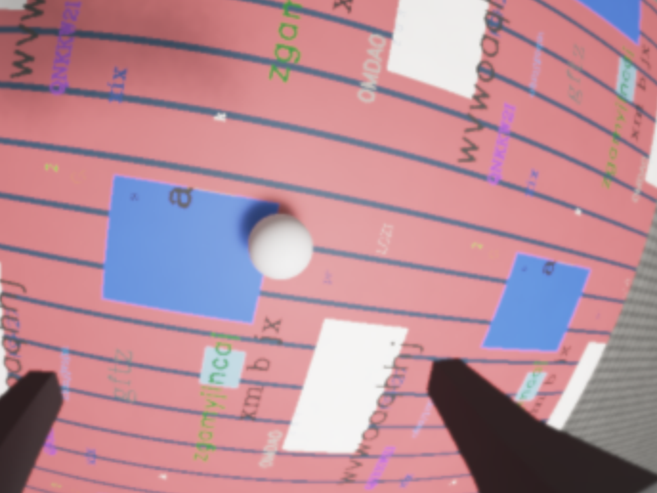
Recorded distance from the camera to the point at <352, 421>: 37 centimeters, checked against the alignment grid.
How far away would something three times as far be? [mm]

Going by the figure you gave, it's 1110 mm.

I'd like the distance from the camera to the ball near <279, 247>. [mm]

Relative to the camera, the ball near <279, 247> sits at a depth of 256 mm.

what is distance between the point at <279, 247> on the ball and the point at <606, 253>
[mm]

As the crow flies, the point at <279, 247> on the ball to the point at <606, 253> is 357 mm.

